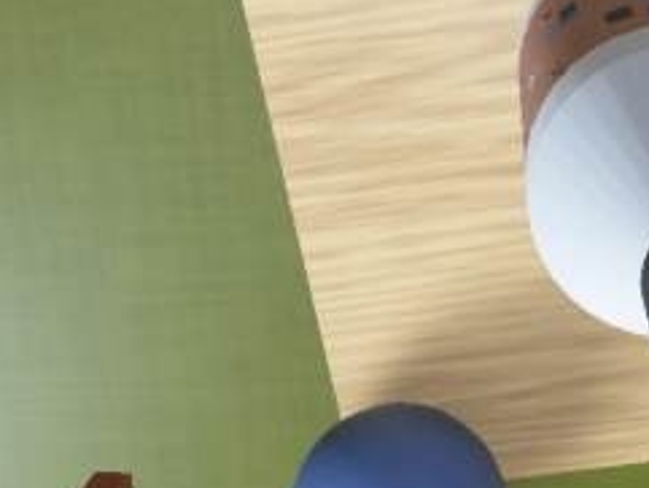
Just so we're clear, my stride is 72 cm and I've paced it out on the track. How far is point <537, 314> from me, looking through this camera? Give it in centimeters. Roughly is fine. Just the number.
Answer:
40
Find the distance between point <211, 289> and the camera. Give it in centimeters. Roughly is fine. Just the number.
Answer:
42
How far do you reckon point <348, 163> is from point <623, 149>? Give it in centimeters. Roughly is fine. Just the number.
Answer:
17
